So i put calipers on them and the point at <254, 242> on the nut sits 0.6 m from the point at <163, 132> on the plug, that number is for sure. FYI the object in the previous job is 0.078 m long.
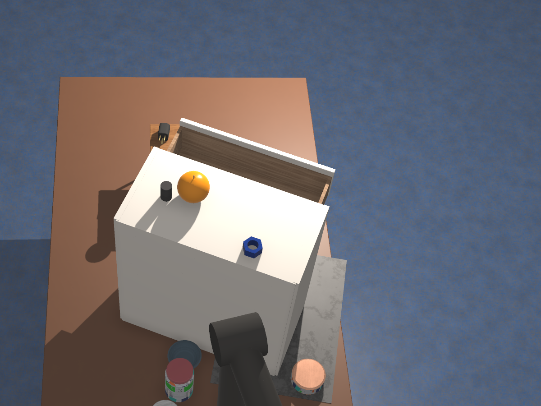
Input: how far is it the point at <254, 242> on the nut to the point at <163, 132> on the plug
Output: 0.6 m.
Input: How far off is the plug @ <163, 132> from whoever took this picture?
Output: 2.52 m.
